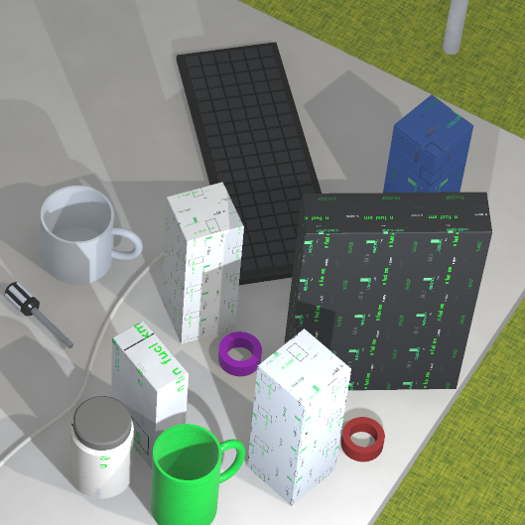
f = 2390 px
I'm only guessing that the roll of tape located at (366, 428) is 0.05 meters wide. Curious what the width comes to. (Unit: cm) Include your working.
Depth: about 270.5 cm
Edge pixels: (341, 435), (384, 442)
Apparent size = sqrt((384 - 341)^2 + (442 - 435)^2) = 44 px
Physical size = depth * apparent size / focal length = 270.5 * 44 / 2390 = 5.0 cm
